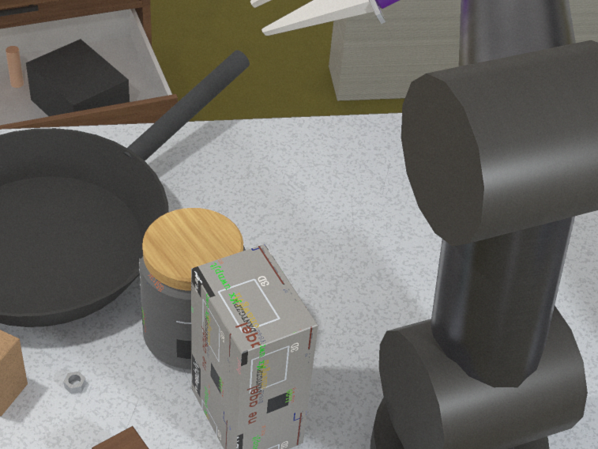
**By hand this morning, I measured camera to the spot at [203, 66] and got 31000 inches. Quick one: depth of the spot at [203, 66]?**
Roughly 103.2 inches. The 31000 inches figure must have the wrong number or unit.

